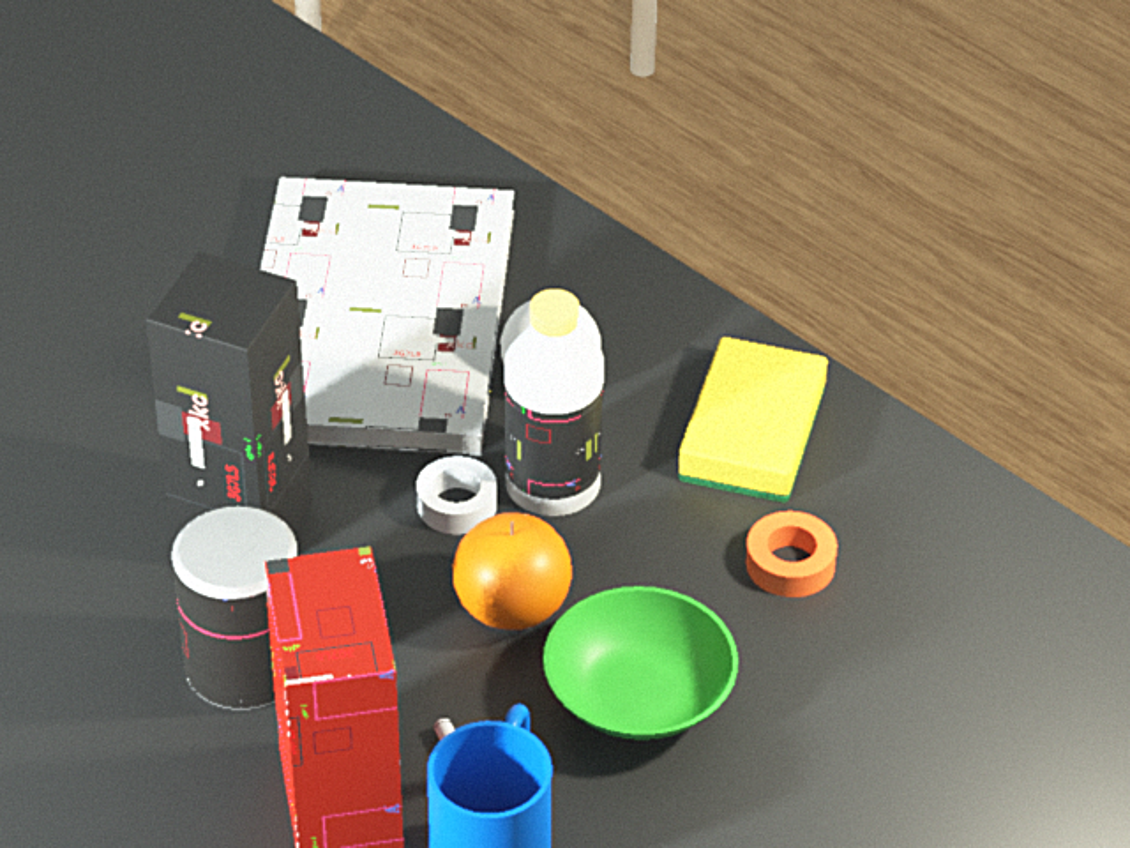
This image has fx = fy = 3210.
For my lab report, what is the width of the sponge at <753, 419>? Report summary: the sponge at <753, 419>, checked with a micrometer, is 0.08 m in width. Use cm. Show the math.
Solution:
True size = 8.0 cm, as given
So the width is 8.0 cm.
